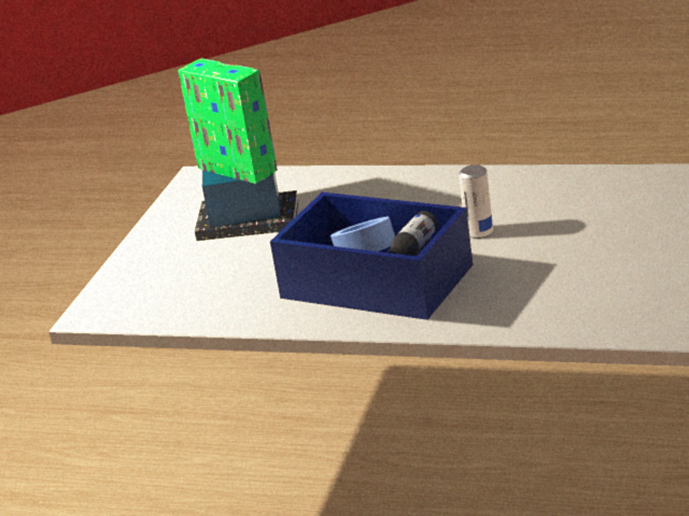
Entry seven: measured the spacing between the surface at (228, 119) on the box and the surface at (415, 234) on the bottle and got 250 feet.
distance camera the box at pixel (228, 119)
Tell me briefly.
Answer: 9.7 feet, roughly.
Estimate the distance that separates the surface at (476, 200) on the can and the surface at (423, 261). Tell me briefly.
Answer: Somewhere around 0.9 feet.
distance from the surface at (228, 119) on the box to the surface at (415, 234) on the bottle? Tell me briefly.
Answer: That 250 feet doesn't fit this picture. I'd estimate 1.6 feet.
